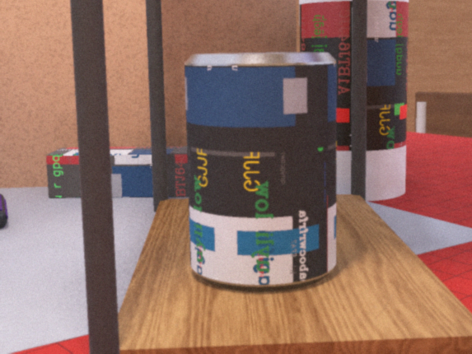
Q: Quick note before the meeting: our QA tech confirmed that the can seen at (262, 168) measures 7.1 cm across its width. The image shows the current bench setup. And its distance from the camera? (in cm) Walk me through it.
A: Real size ≈ 7.1 cm (from the question)
Opposite edges: (188, 172), (335, 172)
Size in pixels = 335 − 188 = 147 px
Focal length ≈ 710 px
Distance = focal length × real size ÷ size in pixels = 710 × 7.1 ÷ 147 = 34.3 cm
